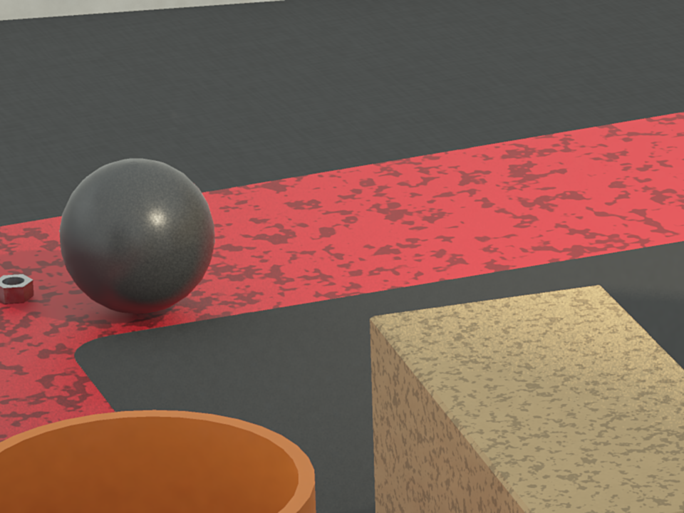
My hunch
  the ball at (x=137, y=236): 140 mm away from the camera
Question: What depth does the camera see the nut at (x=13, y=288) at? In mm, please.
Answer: 967 mm

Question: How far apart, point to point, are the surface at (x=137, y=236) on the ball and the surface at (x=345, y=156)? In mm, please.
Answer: 2705 mm

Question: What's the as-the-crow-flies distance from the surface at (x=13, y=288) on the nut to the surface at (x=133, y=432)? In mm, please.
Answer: 303 mm

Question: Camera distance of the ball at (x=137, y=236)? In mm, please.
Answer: 933 mm

